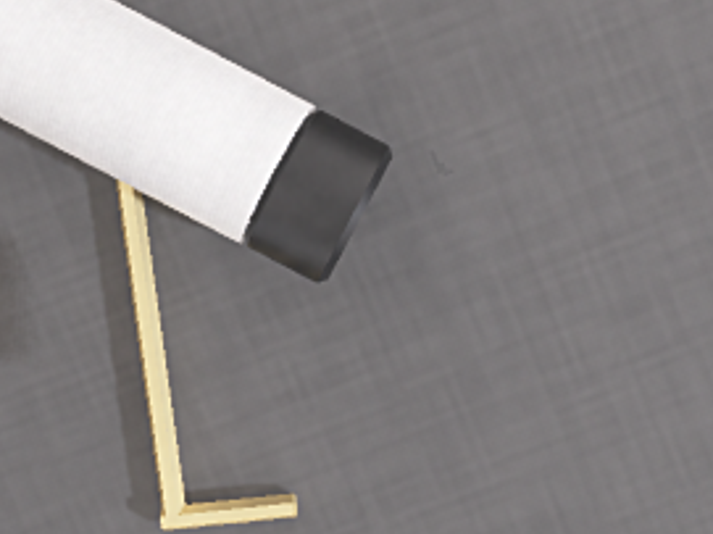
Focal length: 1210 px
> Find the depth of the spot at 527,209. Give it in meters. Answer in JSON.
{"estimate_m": 0.155}
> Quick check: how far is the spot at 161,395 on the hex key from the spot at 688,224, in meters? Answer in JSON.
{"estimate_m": 0.071}
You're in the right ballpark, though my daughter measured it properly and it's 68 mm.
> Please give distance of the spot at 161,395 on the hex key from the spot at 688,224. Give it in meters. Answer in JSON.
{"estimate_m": 0.068}
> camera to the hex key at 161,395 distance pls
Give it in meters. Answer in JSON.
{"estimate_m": 0.152}
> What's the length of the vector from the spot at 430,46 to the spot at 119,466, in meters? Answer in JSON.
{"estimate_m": 0.066}
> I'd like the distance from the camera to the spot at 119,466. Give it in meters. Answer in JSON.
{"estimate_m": 0.157}
